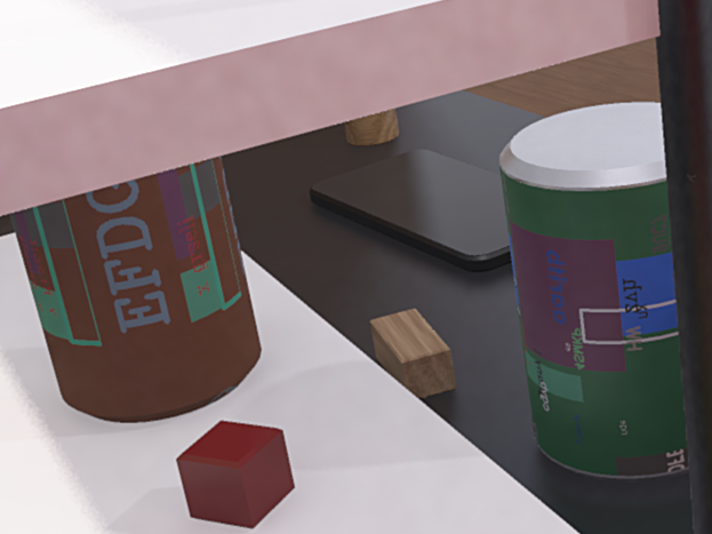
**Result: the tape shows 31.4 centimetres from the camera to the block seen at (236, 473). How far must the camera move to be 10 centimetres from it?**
21.4 centimetres.

